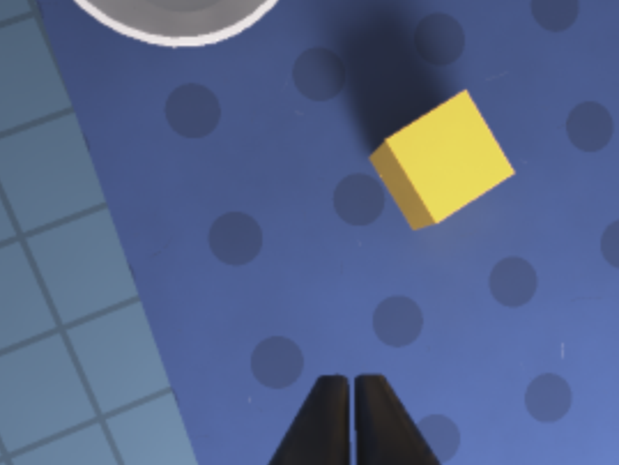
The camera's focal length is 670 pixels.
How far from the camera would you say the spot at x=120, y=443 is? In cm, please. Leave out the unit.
28.4
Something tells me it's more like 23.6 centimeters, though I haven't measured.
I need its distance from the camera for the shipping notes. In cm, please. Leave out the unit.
28.4
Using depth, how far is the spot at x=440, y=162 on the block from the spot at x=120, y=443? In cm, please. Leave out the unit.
17.8
